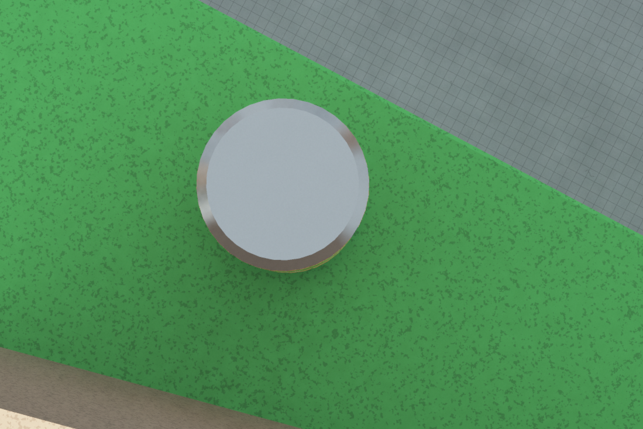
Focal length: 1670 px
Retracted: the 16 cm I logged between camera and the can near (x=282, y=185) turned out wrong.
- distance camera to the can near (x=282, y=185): 64 cm
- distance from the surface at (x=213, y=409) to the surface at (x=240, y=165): 14 cm
